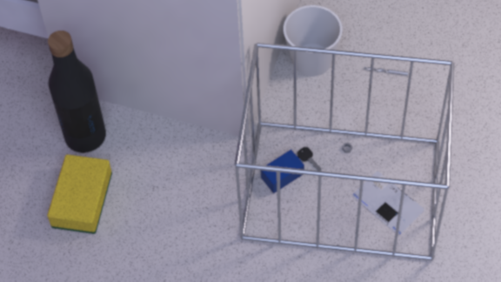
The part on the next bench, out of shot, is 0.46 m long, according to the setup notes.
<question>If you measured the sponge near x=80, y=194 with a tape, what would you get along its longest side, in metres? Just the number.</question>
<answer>0.1</answer>
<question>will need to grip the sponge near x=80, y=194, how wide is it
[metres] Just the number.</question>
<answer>0.07</answer>
